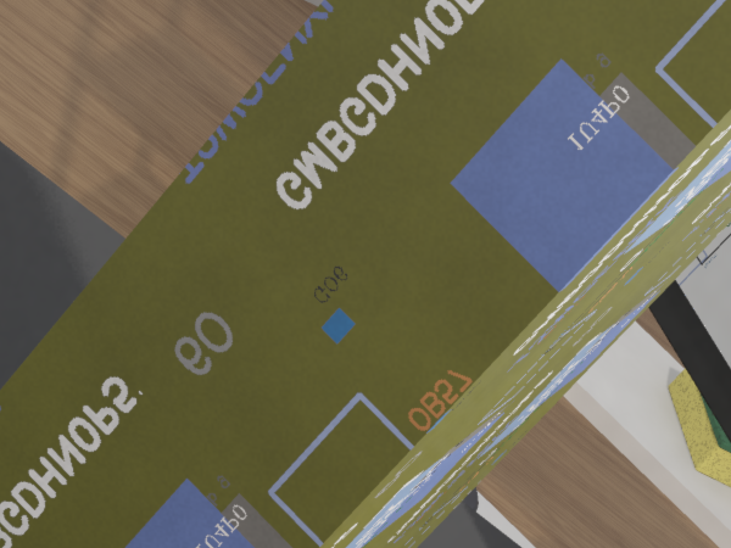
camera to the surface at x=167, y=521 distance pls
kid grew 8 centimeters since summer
44.3 centimeters
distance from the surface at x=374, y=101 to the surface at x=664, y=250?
11.6 centimeters
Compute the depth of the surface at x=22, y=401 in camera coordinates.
44.9 centimeters
